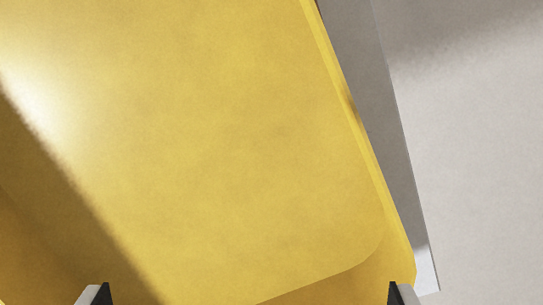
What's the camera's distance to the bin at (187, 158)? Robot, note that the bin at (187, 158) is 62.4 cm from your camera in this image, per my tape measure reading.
62.4 cm.
